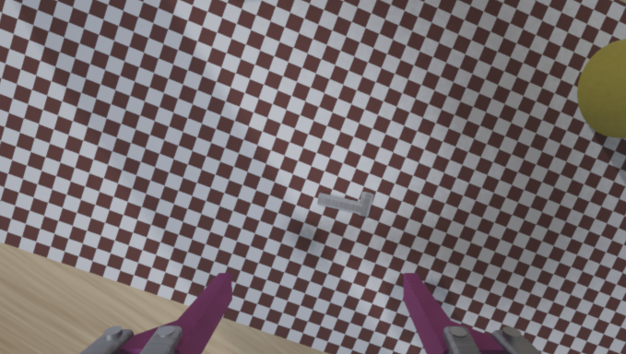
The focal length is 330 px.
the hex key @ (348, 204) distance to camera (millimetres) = 232
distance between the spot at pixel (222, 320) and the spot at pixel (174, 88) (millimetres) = 171
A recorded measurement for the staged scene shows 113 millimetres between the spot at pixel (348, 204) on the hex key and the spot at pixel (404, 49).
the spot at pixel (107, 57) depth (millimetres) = 226
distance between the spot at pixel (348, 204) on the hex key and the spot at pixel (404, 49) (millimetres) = 113
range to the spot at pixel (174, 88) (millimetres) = 229
